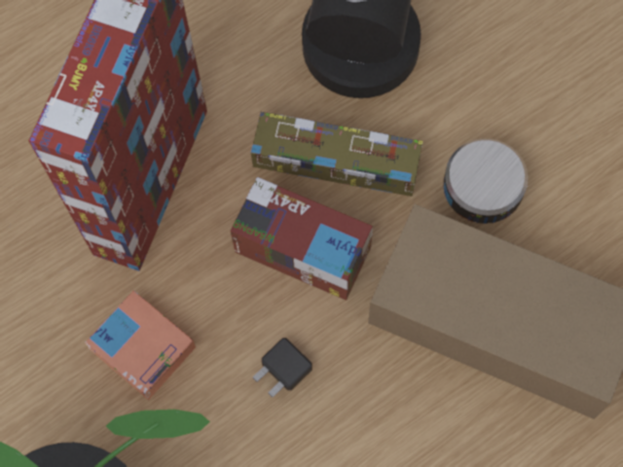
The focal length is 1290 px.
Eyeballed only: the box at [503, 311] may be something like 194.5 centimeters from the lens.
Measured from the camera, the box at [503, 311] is 123.3 centimeters away.
